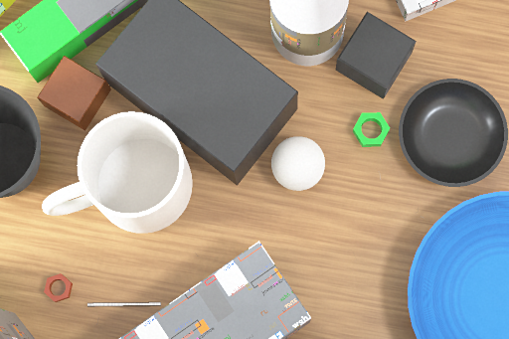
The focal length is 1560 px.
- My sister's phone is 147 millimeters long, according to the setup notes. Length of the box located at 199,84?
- ~145 millimeters
